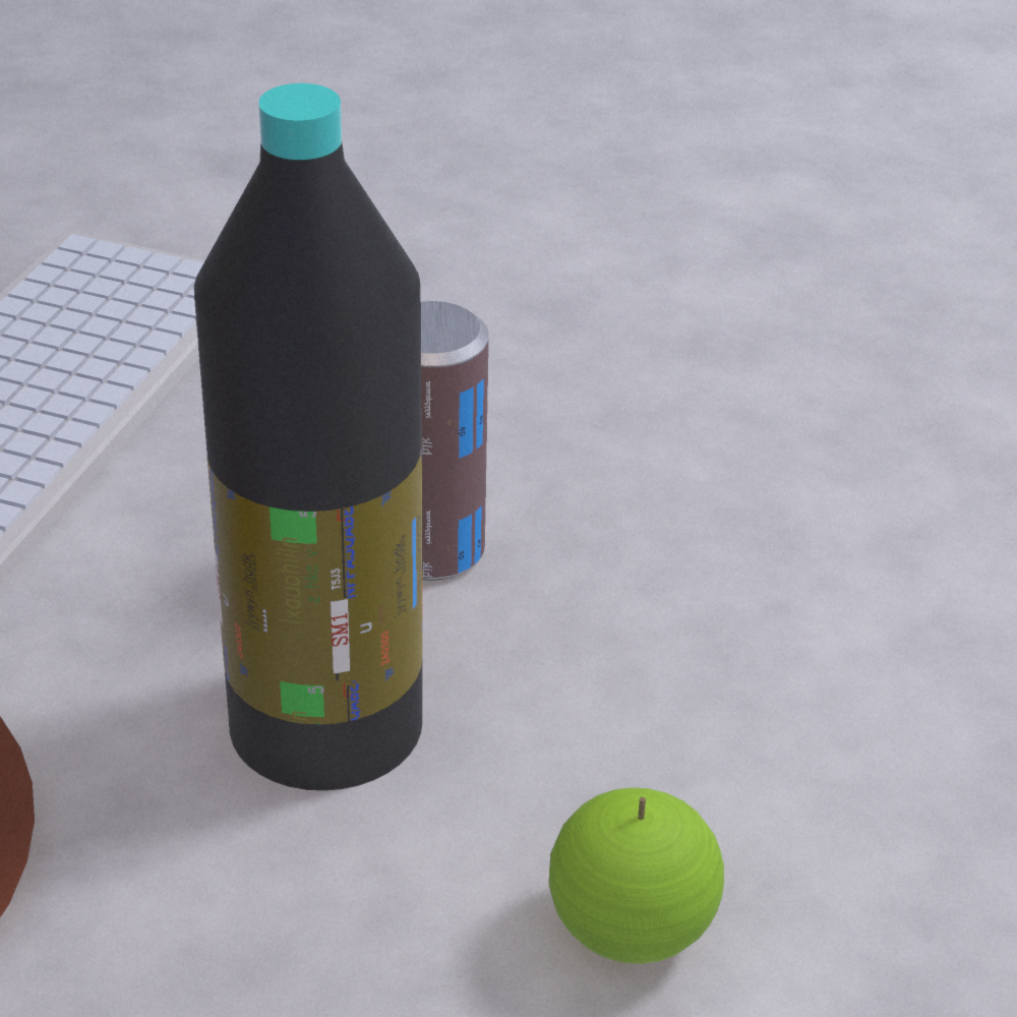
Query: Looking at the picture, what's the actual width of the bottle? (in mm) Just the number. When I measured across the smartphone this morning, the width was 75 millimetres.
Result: 86
